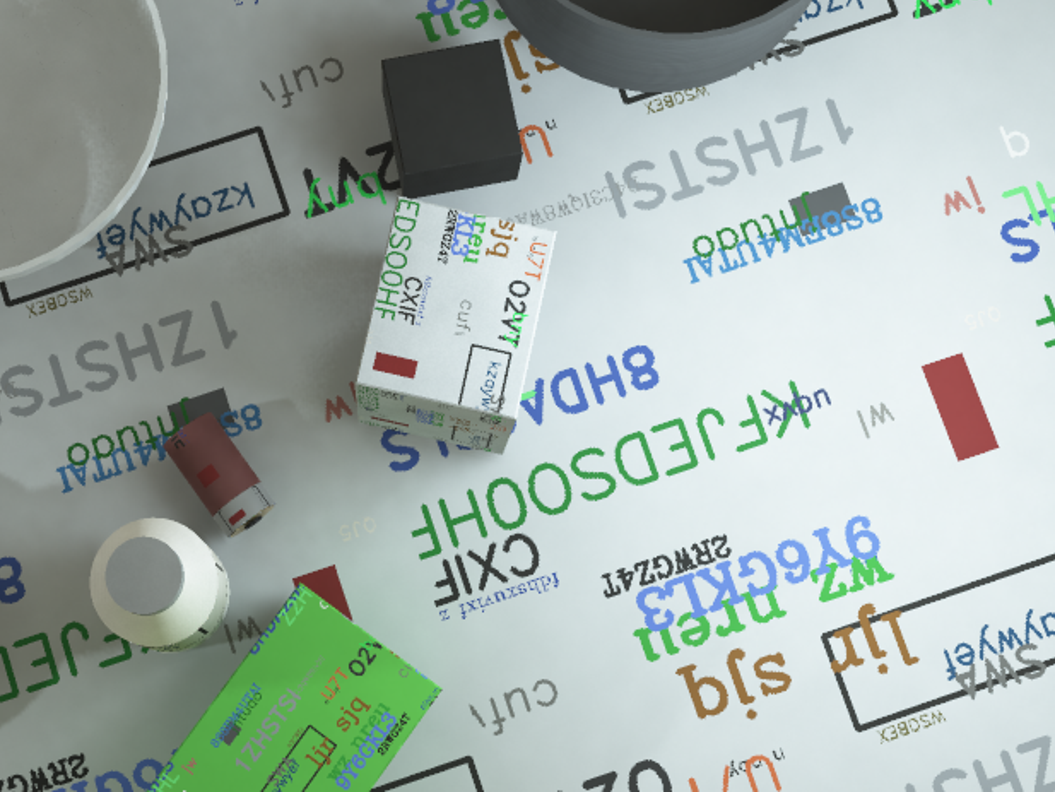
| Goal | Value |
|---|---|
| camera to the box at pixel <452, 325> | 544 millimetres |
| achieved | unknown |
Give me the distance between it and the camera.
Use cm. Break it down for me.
Actual size ≈ 6.6 cm
Endpoints: (373, 308), (533, 343)
Apparent size = sqrt((533 - 373)^2 + (343 - 308)^2) = 164 px
Focal length ≈ 2440 px
Distance = focal length * actual size / apparent size = 2440 * 6.6 / 164 = 98.2 cm
